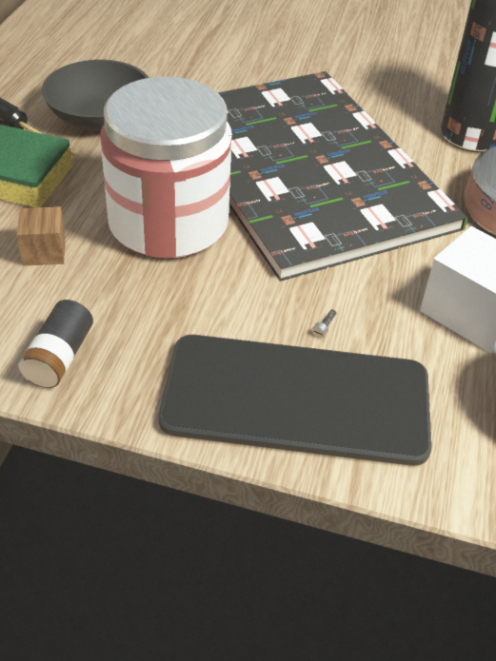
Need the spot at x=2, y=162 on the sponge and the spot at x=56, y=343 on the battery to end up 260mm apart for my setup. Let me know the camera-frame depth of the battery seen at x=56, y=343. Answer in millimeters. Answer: Roughly 490mm.
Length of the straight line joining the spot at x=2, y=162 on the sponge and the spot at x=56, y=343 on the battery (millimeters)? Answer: Roughly 187mm.
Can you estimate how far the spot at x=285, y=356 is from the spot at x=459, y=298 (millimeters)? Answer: Roughly 115mm.
